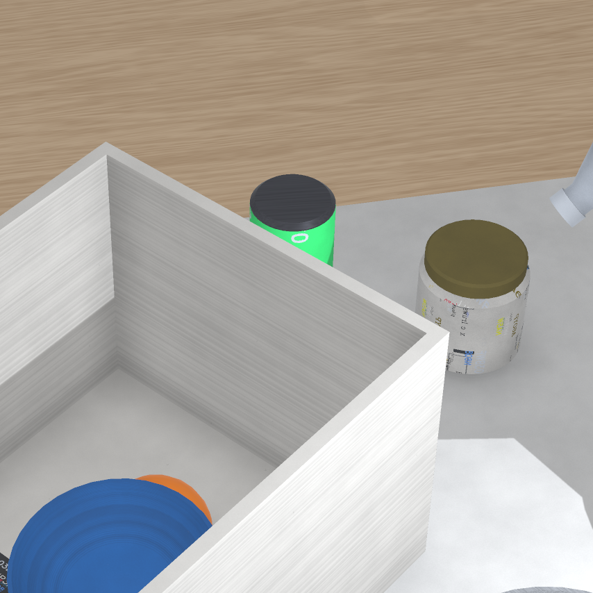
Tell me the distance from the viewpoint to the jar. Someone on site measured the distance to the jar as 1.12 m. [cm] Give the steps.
Distance from the camera ≈ 112.0 cm (your figure)
No estimate is needed, so the answer is 112.0 cm.
